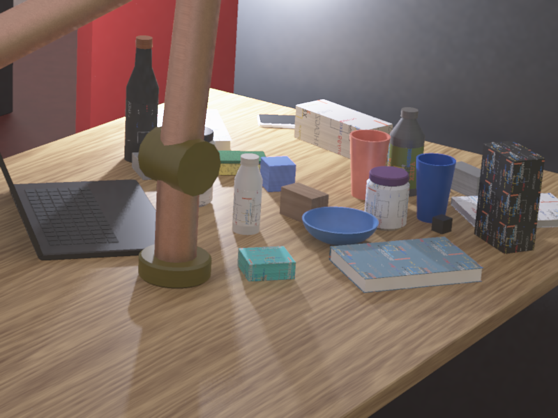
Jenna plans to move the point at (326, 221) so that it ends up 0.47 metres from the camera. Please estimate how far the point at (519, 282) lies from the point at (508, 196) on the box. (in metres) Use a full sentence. A straight line from the point at (508, 196) on the box to the point at (519, 282) would be 0.16 metres long.
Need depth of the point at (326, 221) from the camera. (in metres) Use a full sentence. The point at (326, 221) sits 2.91 metres from the camera.
